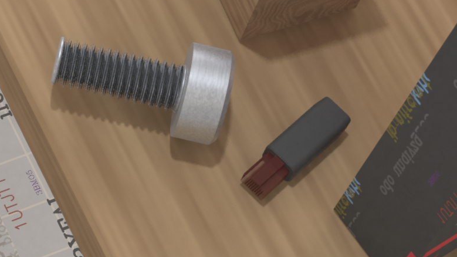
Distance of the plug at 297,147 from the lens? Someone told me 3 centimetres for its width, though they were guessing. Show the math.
True span: about 1.6 cm
Edges: (281, 133), (308, 163)
Span in pixels = sqrt((308 - 281)^2 + (163 - 133)^2) = 40 px
Focal length: about 1860 px
Depth = focal length * true span / span in pixels = 1860 * 1.6 / 40 = 74.4 cm
